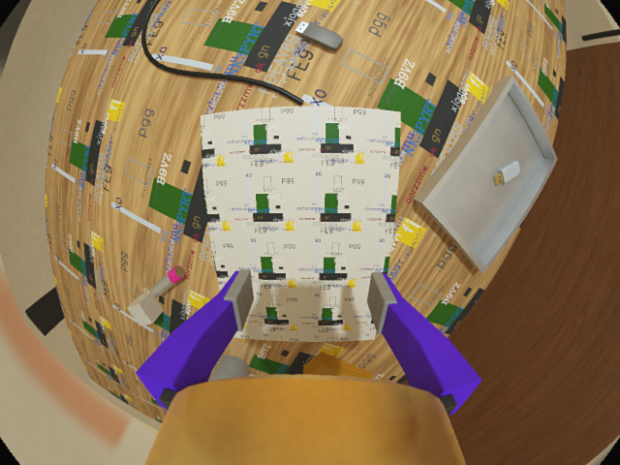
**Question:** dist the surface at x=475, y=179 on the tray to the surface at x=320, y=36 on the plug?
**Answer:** 234 millimetres.

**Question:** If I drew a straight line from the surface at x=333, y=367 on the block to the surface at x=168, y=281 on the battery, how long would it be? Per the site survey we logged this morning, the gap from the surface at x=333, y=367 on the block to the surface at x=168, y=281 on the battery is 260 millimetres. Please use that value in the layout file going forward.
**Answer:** 260 millimetres.

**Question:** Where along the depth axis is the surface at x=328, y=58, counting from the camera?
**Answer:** 189 millimetres.

